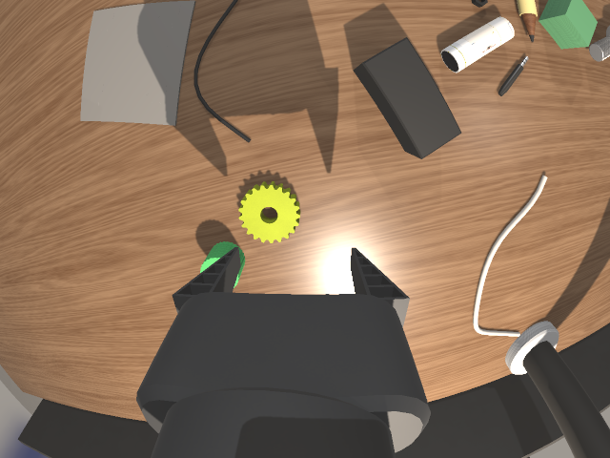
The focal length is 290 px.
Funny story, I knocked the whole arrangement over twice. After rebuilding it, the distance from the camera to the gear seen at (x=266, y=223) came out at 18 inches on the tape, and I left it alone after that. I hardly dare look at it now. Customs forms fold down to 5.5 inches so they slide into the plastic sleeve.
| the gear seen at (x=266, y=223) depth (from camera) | 18 inches |
